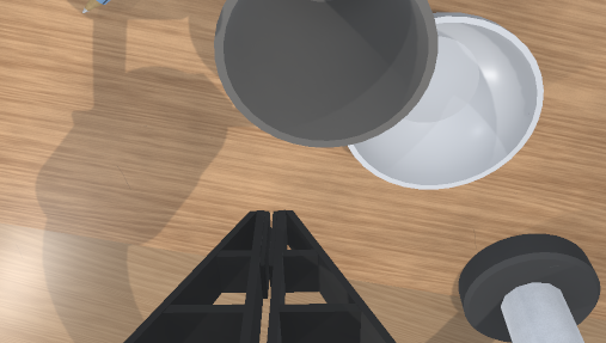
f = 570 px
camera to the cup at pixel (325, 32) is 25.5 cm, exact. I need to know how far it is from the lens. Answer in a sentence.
In camera coordinates, the cup at pixel (325, 32) has a depth of 25.5 cm.
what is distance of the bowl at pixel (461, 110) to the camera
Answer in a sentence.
Measured from the camera, the bowl at pixel (461, 110) is 31.5 cm away.
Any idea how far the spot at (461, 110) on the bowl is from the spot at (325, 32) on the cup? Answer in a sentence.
The 3D distance between the spot at (461, 110) on the bowl and the spot at (325, 32) on the cup comes to 10.3 cm.
